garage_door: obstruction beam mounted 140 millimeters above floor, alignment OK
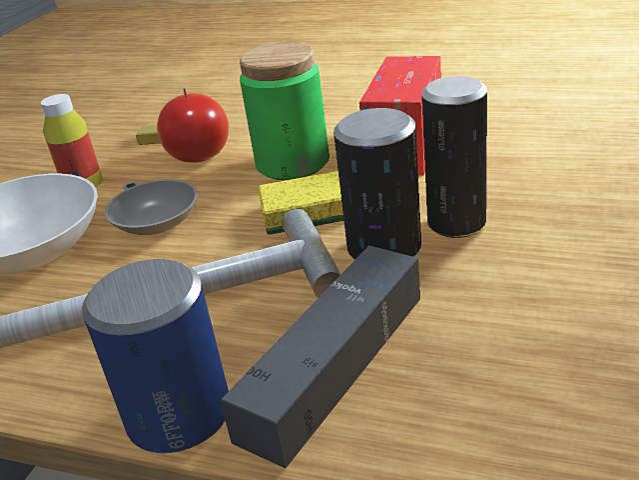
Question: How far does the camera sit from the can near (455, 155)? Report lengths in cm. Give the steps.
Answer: Real size ~ 5.2 cm
Endpoints: (424, 157), (486, 157)
Apparent size = 486 - 424 = 62 px
Focal length ~ 740 px
Distance from the camera = focal length * real size / apparent size = 740 * 5.2 / 62 = 62.1 cm
